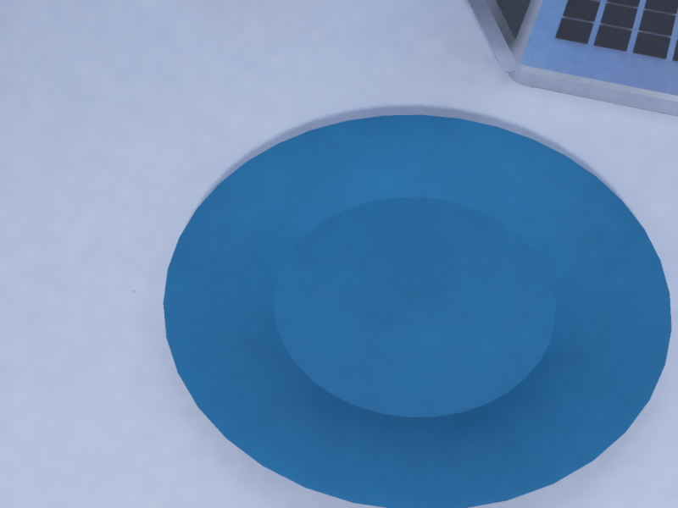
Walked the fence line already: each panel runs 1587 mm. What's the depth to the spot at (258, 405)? 375 mm.
